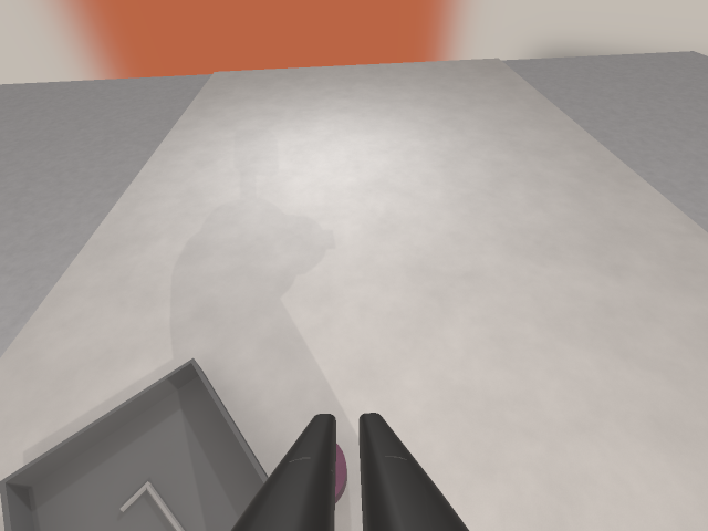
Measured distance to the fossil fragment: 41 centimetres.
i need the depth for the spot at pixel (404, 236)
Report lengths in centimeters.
53.9 centimetres.

